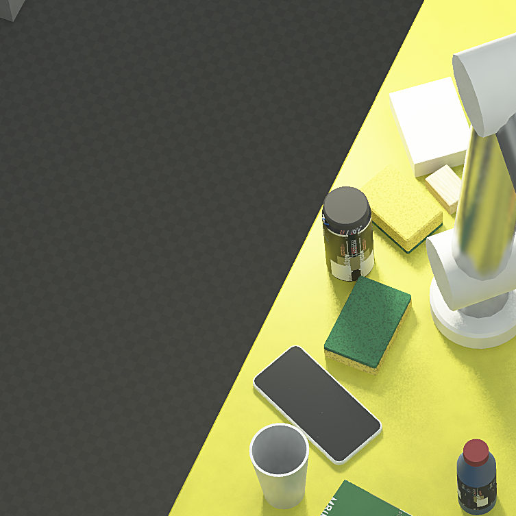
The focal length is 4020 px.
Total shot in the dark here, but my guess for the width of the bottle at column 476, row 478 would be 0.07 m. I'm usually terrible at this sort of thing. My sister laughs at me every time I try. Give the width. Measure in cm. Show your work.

Distance ≈ 470.0 cm
Edge pixels: (457, 477), (496, 476)
Apparent size = √((496 − 457)² + (477 − 476)²) = 39 px
True size = distance × apparent size / focal length = 470.0 × 39 / 4020 = 4.6 cm
